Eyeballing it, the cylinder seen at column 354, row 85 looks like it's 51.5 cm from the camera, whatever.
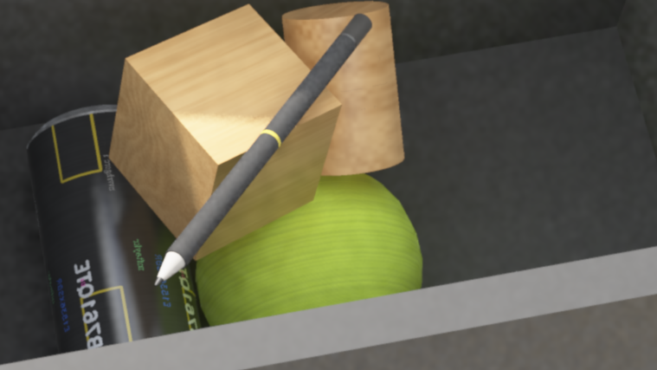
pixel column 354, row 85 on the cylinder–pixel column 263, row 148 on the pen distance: 6.9 cm
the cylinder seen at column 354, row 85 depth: 69.1 cm
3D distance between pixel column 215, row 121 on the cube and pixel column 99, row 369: 13.7 cm
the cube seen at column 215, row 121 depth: 65 cm
